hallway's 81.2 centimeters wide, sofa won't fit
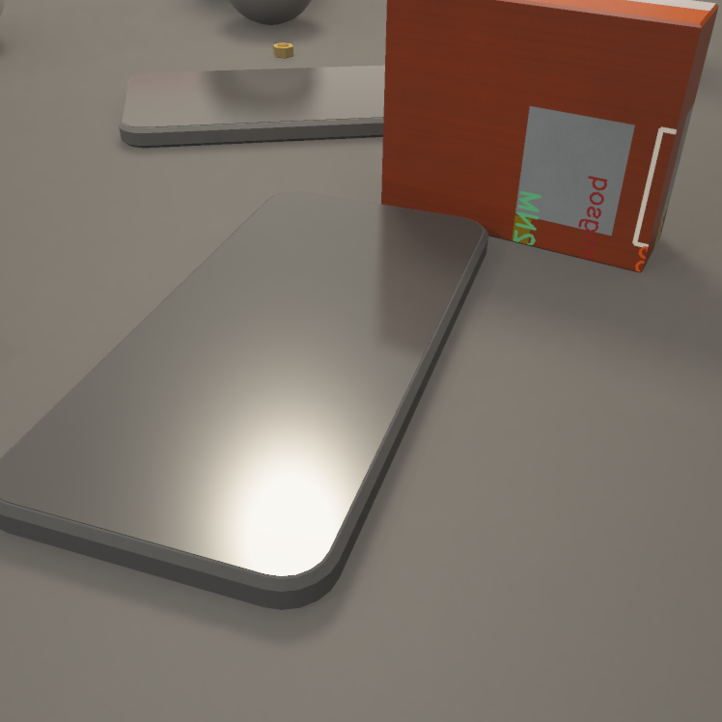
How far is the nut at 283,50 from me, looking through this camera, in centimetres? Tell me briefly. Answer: About 42.6 cm.
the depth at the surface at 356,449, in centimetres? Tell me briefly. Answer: 17 cm.
